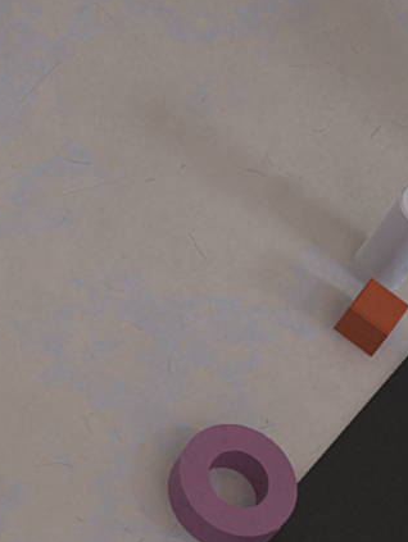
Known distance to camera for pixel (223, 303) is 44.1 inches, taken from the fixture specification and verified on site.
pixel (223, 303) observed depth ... 44.1 inches
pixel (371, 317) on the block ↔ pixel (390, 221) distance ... 2.1 inches
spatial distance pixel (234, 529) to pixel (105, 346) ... 4.9 inches
